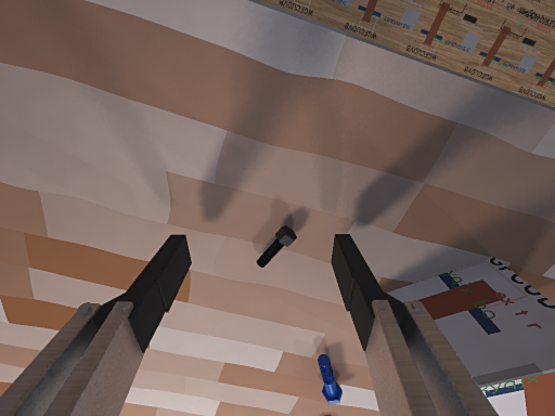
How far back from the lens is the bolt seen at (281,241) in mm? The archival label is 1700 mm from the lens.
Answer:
161
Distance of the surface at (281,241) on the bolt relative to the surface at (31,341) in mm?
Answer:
287
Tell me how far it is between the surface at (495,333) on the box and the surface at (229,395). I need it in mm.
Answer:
275
